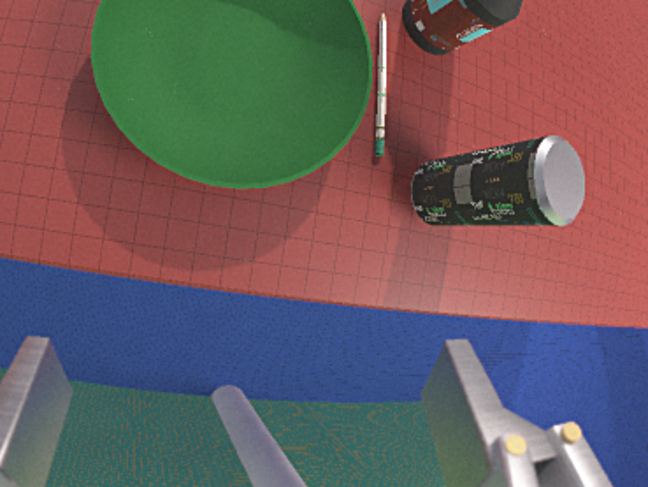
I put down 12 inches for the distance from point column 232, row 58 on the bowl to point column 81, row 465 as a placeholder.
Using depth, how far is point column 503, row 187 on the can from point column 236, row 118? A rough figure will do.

Close to 7 inches.

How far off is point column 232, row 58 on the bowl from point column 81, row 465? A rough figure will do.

Roughly 25 inches in a straight line.

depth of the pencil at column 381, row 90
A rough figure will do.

I'd say 13 inches.

